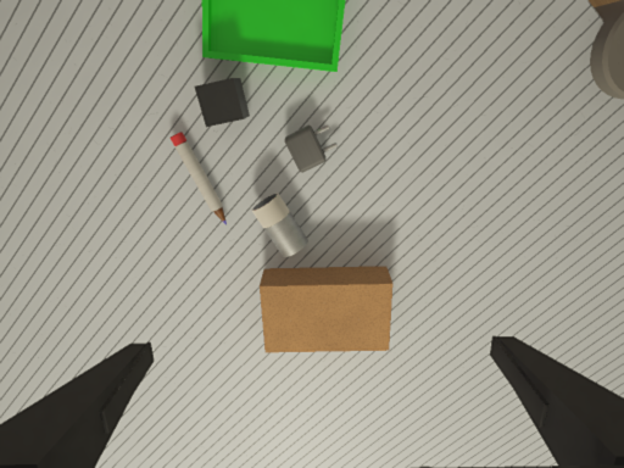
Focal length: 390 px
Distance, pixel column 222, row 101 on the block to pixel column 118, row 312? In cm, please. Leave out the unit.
29.3
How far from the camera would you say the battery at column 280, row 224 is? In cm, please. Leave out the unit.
39.7
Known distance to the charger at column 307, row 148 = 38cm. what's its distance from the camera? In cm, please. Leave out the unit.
38
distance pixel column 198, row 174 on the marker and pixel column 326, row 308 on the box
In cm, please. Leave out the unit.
19.5
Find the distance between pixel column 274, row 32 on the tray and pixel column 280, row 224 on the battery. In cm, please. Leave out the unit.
18.1
